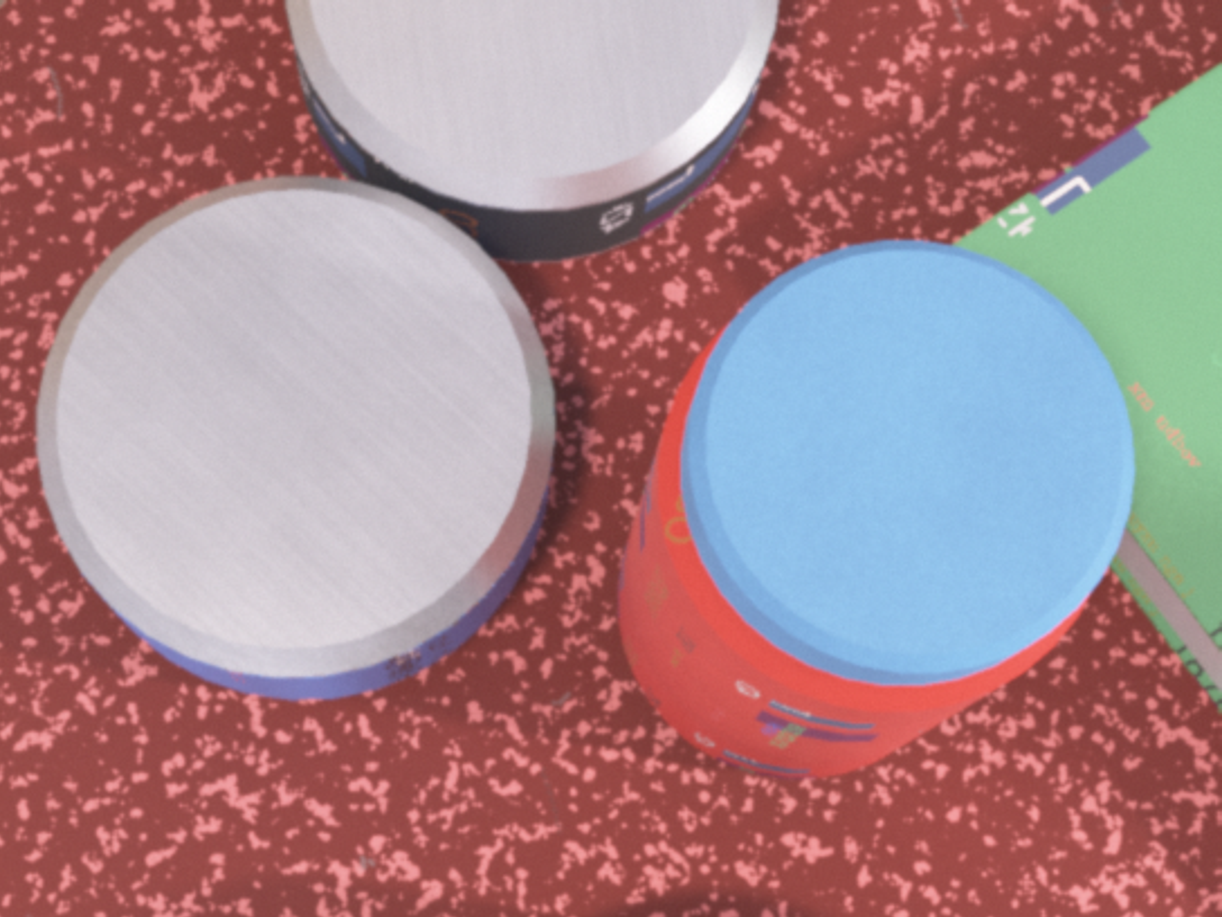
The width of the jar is 60 millimetres.
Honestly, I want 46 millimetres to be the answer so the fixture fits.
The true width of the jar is 60 millimetres.
